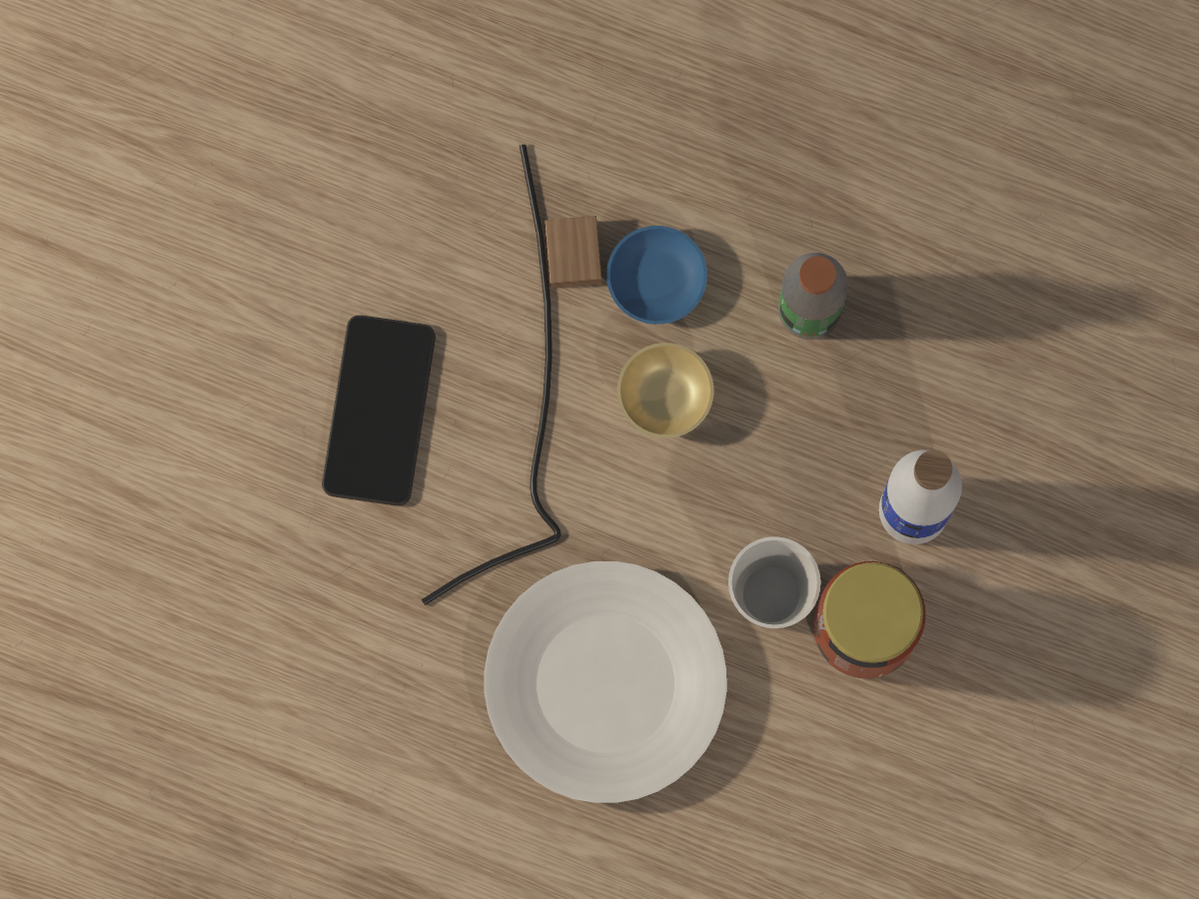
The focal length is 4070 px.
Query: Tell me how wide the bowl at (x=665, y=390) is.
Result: About 0.08 m across.
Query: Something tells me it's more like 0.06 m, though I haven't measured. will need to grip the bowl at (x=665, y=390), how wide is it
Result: My estimate is 0.08 m.
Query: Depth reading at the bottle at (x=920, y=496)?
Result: The bottle at (x=920, y=496) sits about 3.31 m away.
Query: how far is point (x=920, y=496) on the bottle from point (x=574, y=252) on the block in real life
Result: About 0.4 m, straight-line.
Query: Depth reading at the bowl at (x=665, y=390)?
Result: About 3.5 m.
